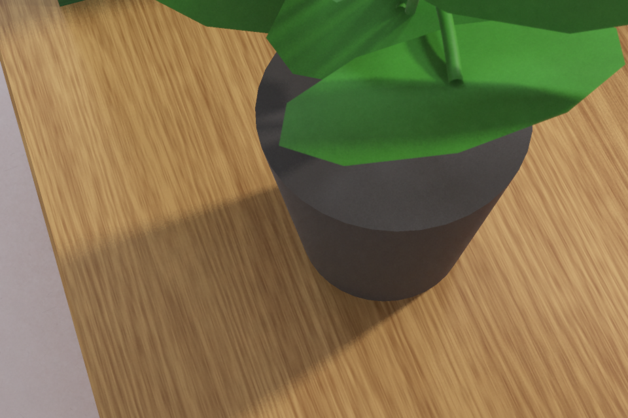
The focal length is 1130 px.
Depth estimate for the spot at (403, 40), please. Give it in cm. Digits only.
39.7
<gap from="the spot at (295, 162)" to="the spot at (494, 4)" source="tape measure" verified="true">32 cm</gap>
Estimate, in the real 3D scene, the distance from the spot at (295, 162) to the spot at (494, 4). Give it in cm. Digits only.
32
